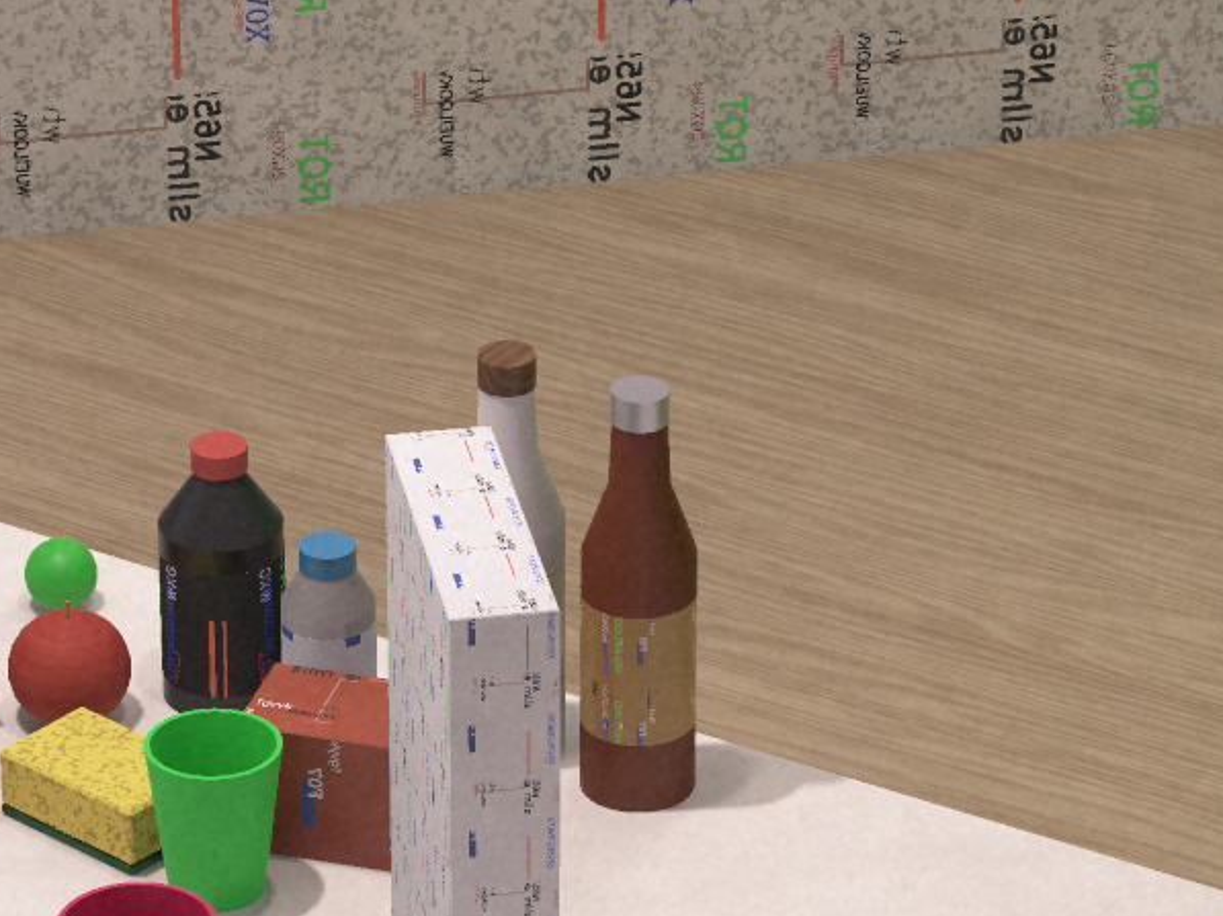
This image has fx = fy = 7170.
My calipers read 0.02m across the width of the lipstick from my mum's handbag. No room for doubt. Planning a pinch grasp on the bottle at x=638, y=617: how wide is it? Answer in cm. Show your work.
Depth ~ 364.6 cm
Edges: (580, 594), (695, 594)
Span in pixels = 695 - 580 = 115 px
True span = depth * span in pixels / focal length = 364.6 * 115 / 7170 = 5.8 cm
